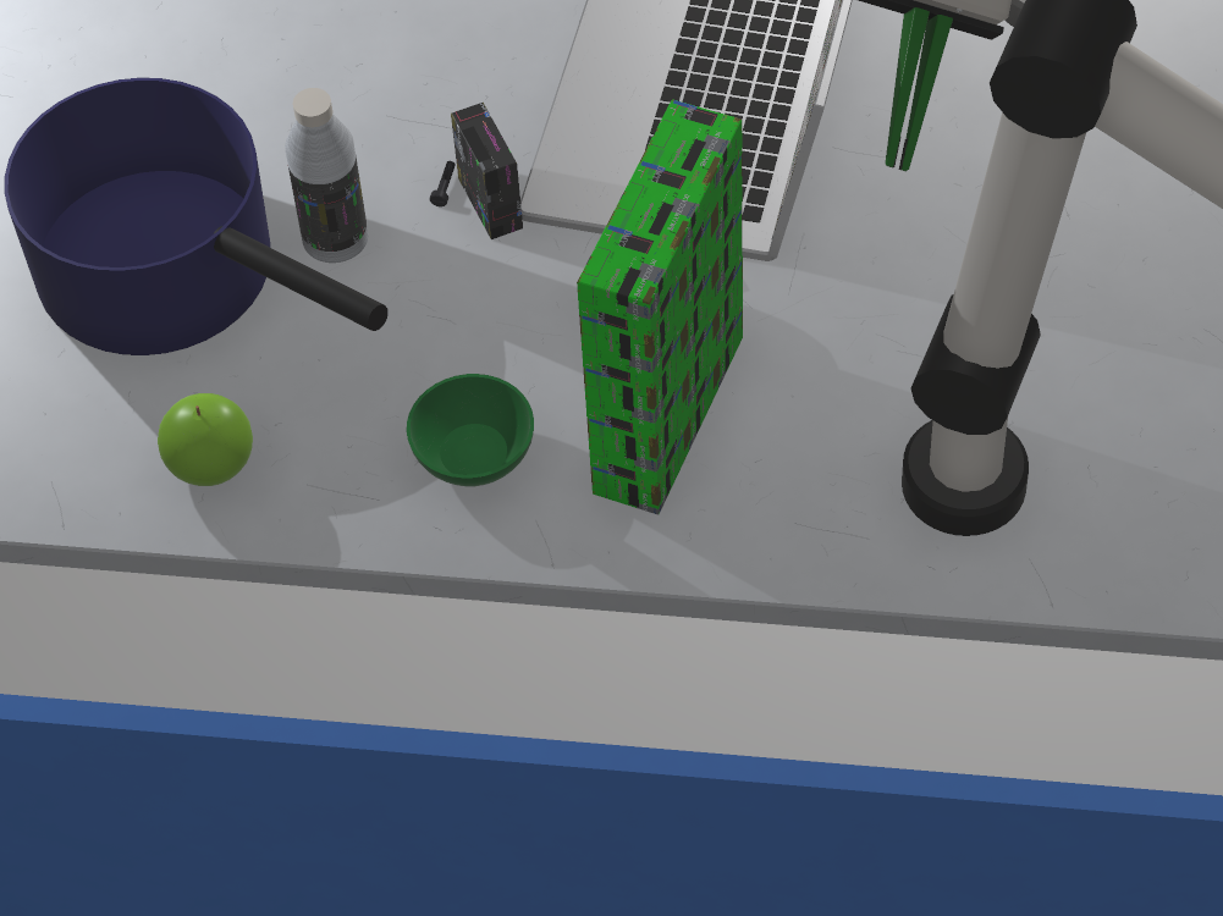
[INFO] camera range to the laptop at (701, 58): 2.66 m.
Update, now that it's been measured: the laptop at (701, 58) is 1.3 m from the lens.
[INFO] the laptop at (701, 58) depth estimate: 1.3 m.
